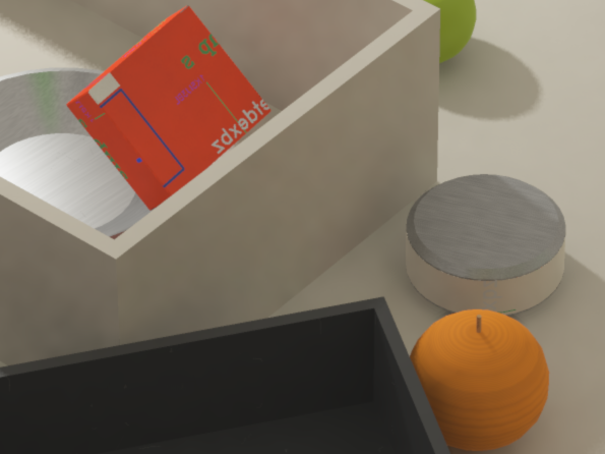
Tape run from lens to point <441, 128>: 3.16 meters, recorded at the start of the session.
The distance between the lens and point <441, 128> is 3.16 meters.
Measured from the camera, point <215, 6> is 3.16 meters away.
